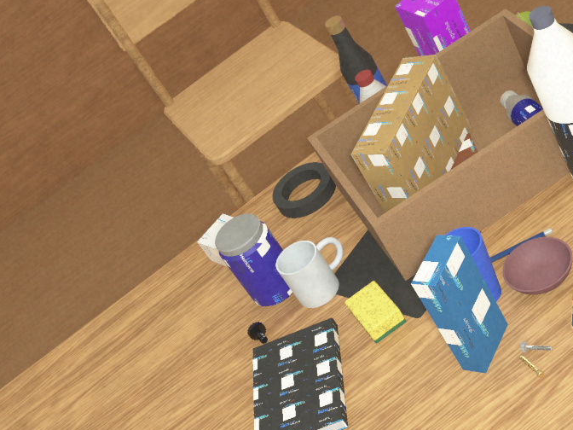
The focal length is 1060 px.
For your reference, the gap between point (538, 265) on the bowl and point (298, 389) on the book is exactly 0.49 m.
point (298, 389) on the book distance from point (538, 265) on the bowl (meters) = 0.49
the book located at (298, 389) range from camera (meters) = 1.94
